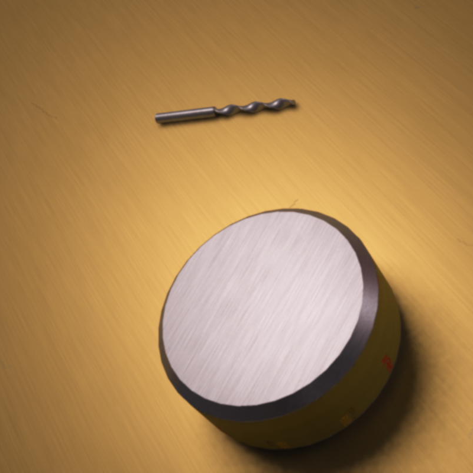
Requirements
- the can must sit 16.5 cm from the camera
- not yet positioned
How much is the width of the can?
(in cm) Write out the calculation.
Depth ≈ 34.7 cm
Edge pixels: (199, 412), (365, 246)
Apparent span = √((365 - 199)² + (412 - 246)²) = 235 px
Focal length ≈ 1000 px
Physical span = depth · apparent span / focal length = 34.7 · 235 / 1000 = 8.2 cm
